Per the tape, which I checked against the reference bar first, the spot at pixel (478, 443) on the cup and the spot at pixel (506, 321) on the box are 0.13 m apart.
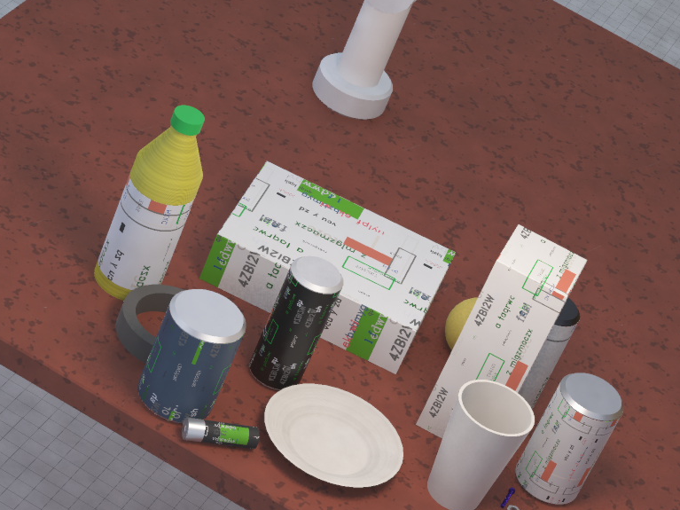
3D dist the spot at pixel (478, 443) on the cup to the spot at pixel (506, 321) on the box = 0.13 m
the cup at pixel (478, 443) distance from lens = 2.37 m
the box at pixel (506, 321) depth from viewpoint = 2.42 m
